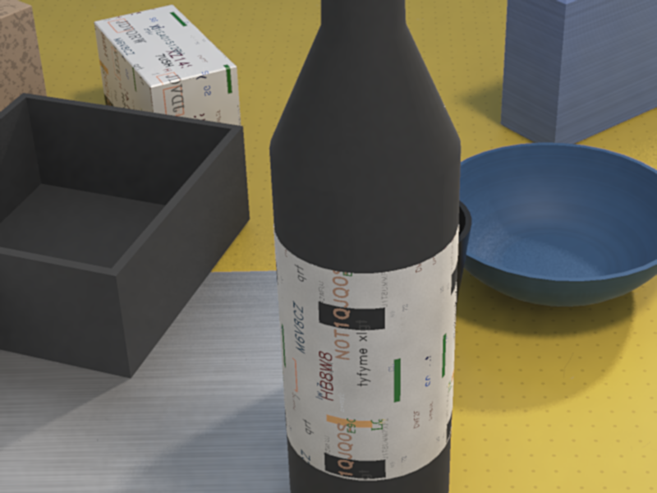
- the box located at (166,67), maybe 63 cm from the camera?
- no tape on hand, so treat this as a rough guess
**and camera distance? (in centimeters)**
Approx. 83.7 cm.

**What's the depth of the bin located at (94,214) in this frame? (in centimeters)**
Approx. 81.3 cm.

